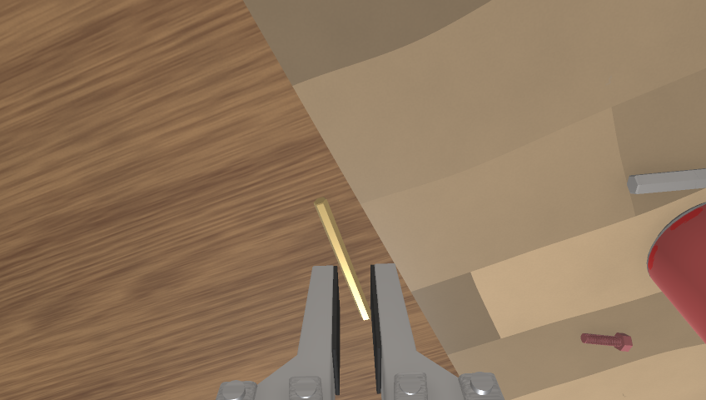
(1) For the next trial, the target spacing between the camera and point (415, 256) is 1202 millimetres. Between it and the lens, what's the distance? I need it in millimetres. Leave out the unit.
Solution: 196
